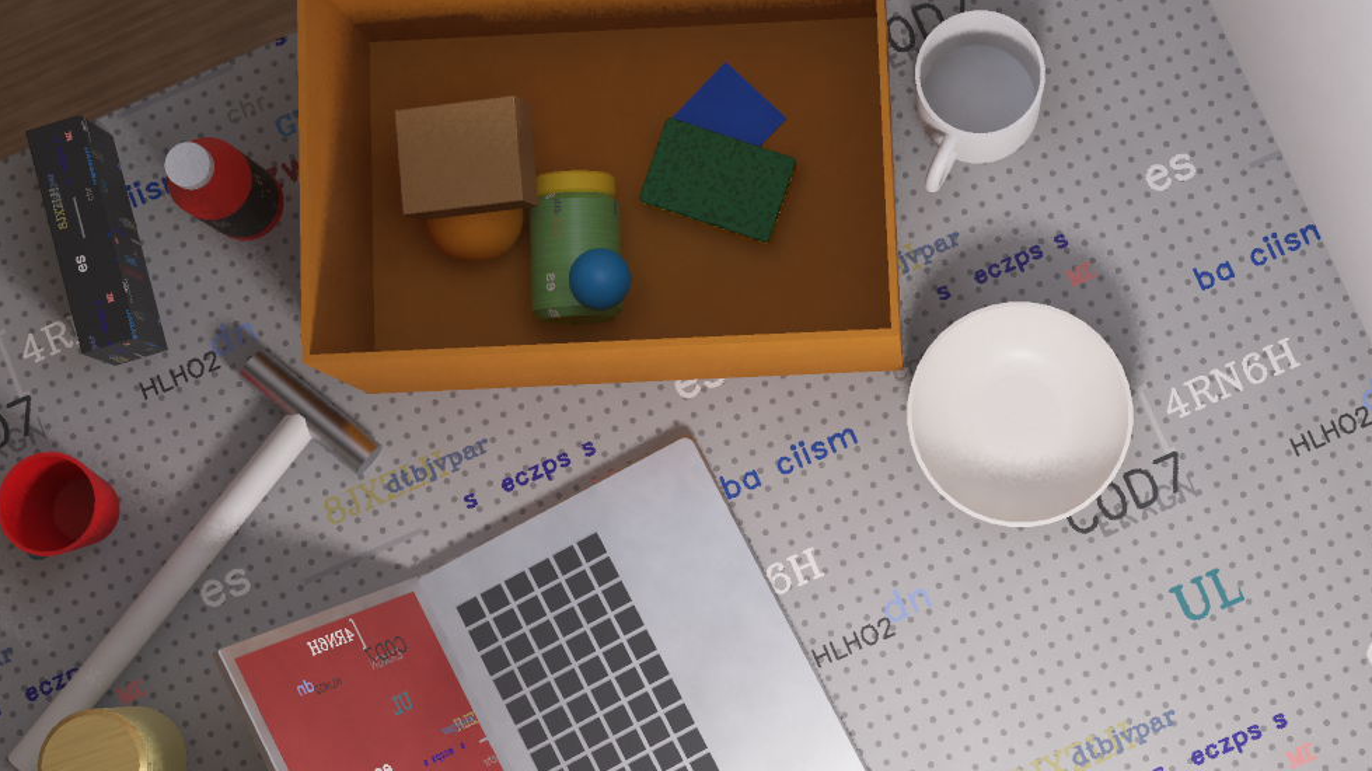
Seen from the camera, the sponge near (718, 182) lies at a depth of 2.01 meters.
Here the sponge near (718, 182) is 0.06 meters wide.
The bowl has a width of 0.14 meters.
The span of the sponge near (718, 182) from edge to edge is 0.06 meters.
